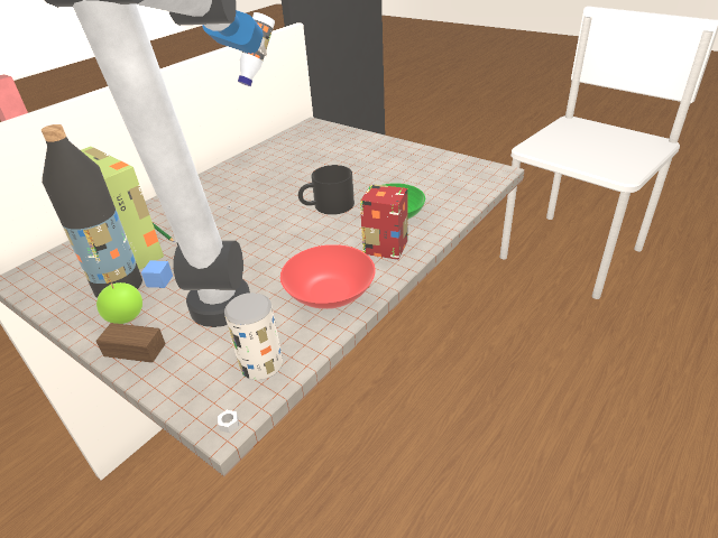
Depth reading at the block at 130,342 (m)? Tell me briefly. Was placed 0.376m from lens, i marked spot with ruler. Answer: The camera sees the block at 130,342 at a depth of 0.376m.
